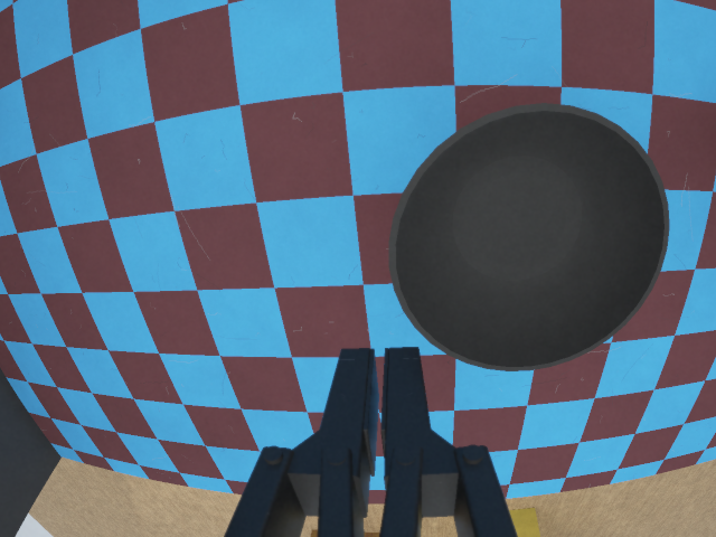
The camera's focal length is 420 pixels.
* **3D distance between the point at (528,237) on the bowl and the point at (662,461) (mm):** 295
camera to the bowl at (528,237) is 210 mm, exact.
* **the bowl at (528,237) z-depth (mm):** 210
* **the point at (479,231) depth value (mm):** 212
